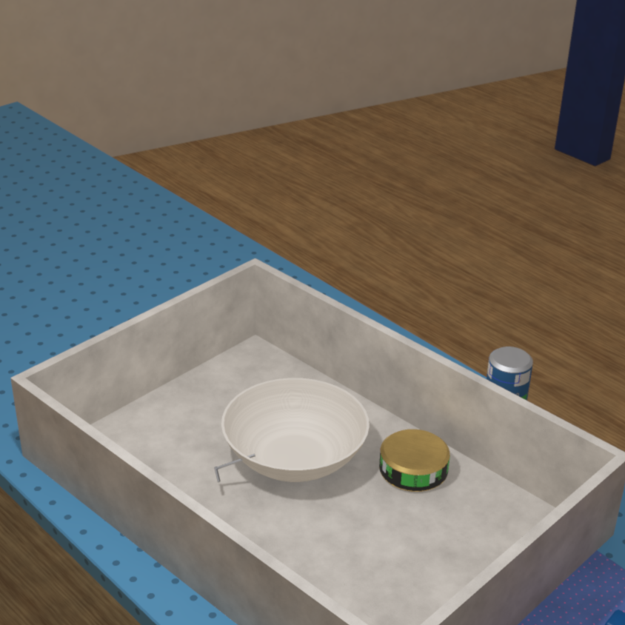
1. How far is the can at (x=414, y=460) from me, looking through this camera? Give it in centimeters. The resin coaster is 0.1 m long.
Roughly 139.1 centimetres from the viewpoint.
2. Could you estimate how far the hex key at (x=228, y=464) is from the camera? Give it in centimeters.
I'd say 137.2 centimetres.
